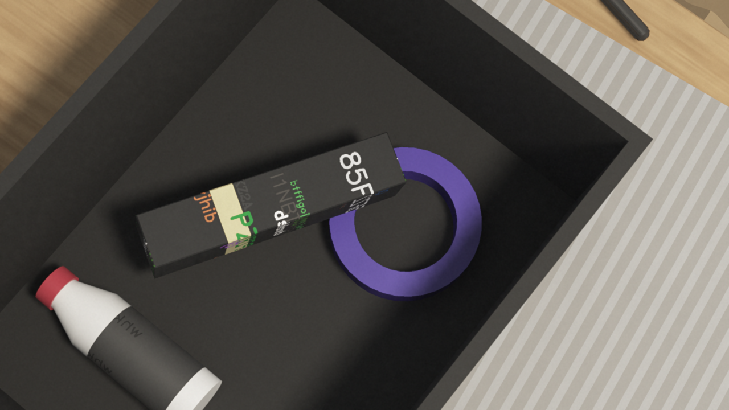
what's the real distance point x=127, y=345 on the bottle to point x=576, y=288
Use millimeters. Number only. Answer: 333
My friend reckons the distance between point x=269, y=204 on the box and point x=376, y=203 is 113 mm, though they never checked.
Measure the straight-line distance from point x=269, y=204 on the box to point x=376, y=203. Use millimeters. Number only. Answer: 114
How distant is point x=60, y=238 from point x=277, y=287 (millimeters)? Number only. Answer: 163
